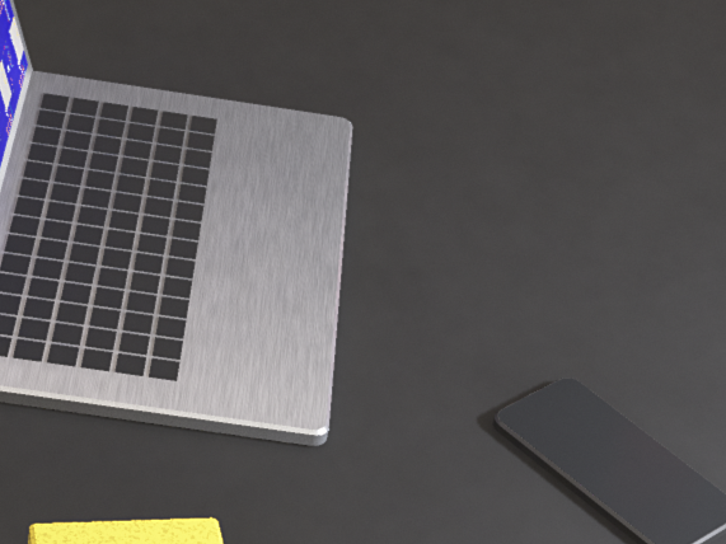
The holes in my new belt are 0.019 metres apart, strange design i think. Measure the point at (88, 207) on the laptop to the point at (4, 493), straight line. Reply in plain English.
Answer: Close to 0.25 metres.
